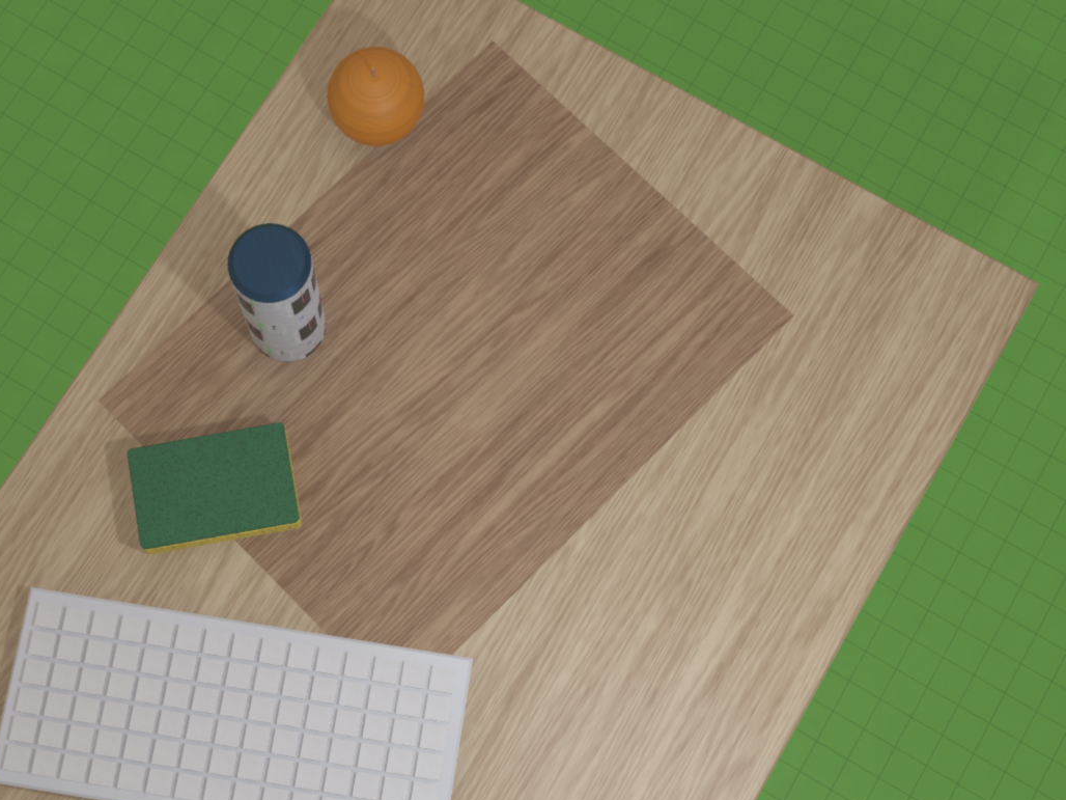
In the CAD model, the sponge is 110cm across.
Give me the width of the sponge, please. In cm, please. About 7.3cm, going by the photo. Is 110cm a typo?
